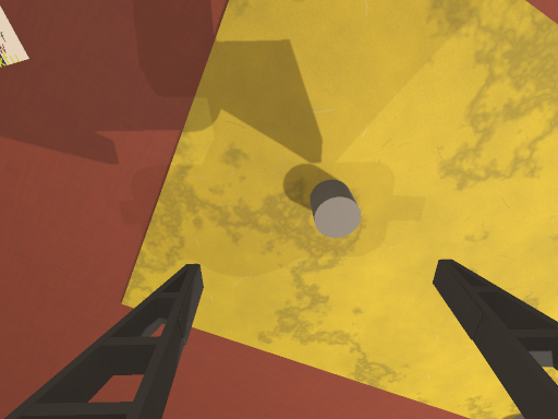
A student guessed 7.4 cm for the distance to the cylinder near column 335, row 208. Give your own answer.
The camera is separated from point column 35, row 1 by 13.2 cm.
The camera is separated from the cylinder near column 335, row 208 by 15.2 cm.
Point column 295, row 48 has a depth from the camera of 14 cm.
